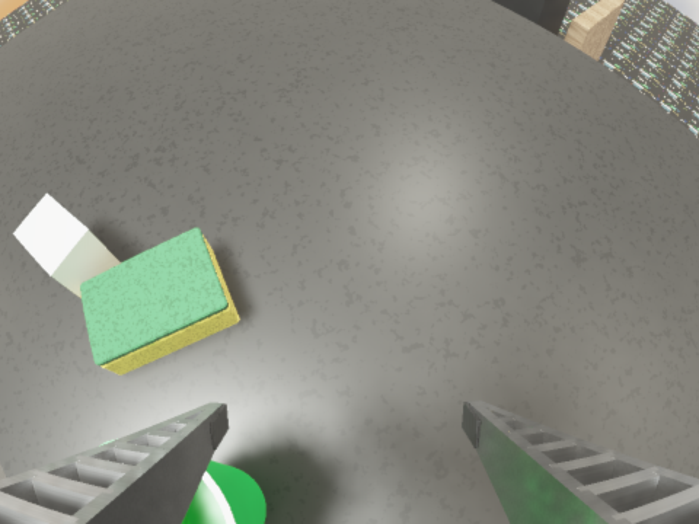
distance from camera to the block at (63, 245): 23 centimetres
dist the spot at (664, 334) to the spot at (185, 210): 40 centimetres
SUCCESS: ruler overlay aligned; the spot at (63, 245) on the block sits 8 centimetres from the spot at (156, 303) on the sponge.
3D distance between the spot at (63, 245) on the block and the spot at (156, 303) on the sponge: 8 centimetres
